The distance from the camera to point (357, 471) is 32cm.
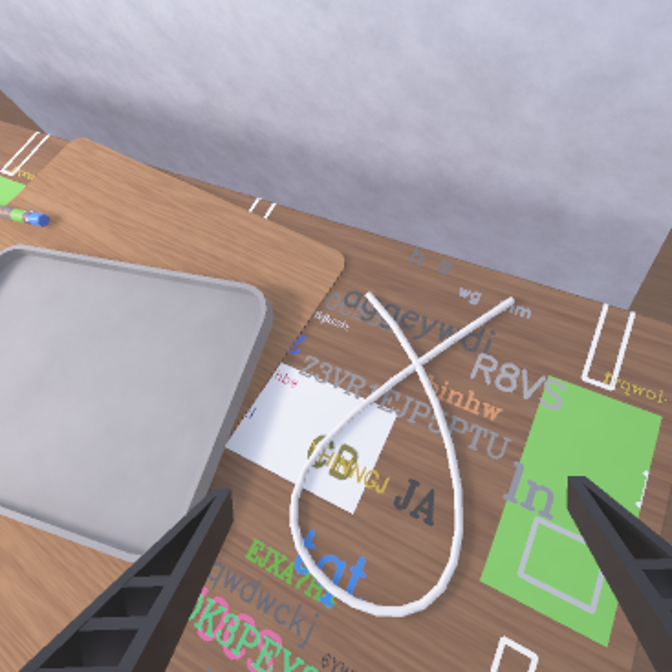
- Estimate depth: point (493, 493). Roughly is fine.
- The camera is 29cm from point (493, 493).
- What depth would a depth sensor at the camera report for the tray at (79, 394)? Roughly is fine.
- The camera is 39cm from the tray at (79, 394).
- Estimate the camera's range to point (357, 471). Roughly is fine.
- It's 32cm away.
